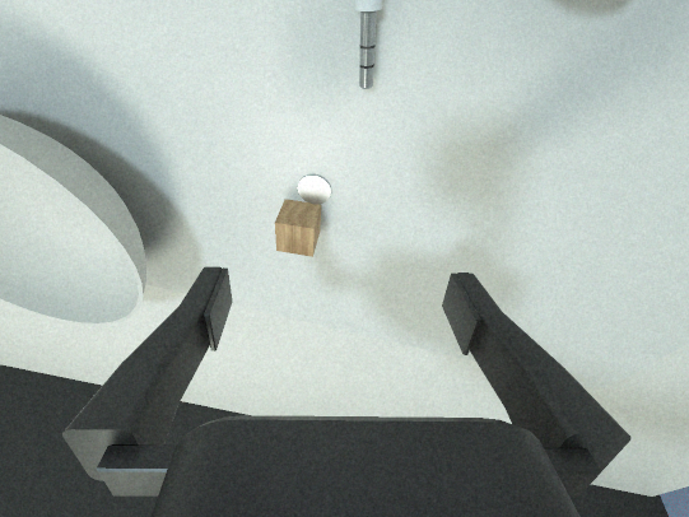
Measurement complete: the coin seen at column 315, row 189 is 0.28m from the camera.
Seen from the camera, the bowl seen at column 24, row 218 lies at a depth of 0.345m.
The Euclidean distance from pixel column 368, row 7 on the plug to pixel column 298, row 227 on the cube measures 0.149m.
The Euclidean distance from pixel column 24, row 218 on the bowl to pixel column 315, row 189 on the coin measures 0.315m.
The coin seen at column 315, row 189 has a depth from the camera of 0.28m.
